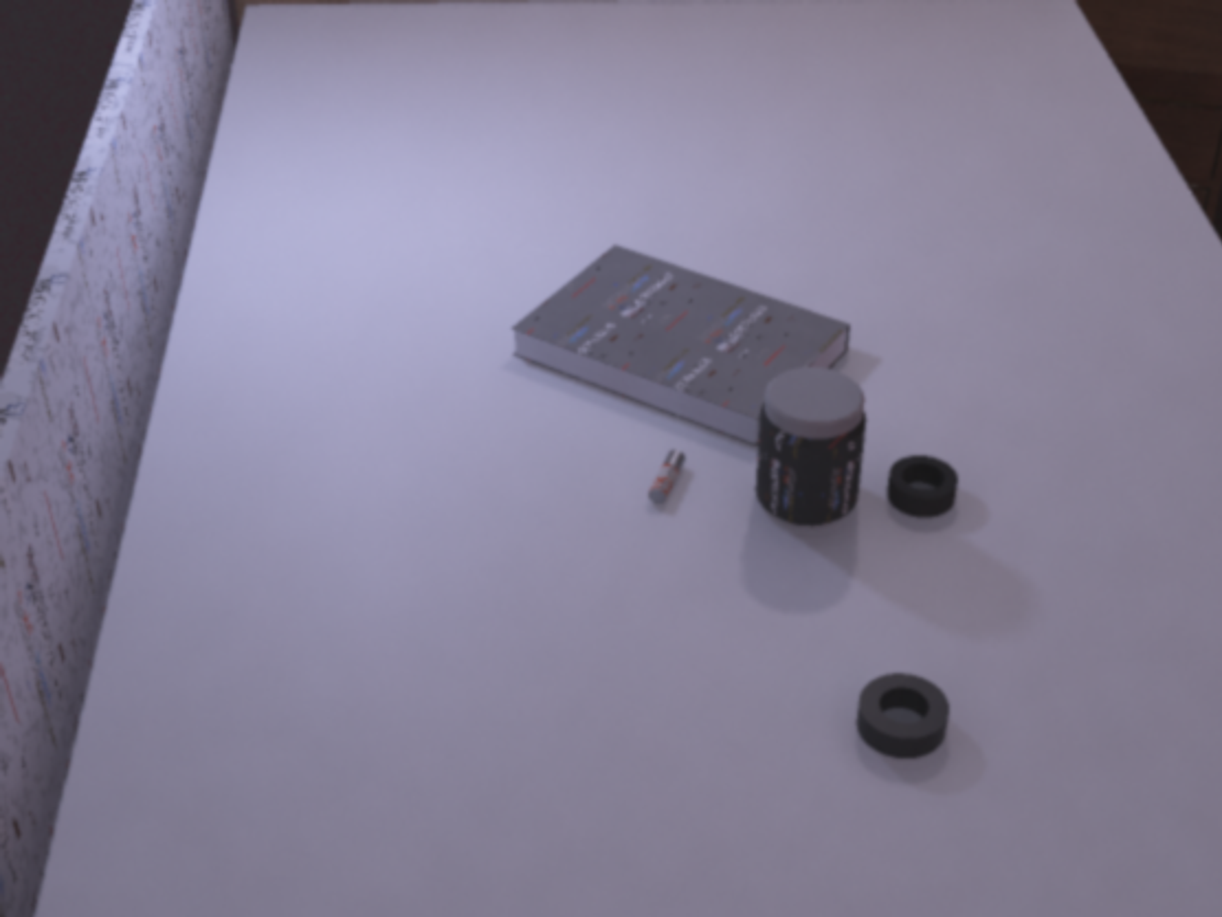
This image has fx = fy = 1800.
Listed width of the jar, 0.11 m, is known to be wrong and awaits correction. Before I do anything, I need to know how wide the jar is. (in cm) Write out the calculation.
Depth ≈ 128.1 cm
Edges: (760, 443), (863, 449)
Span in the image = √((863 − 760)² + (449 − 443)²) = 103 px
Actual span = depth × span in the image / focal length = 128.1 × 103 / 1800 = 7.3 cm
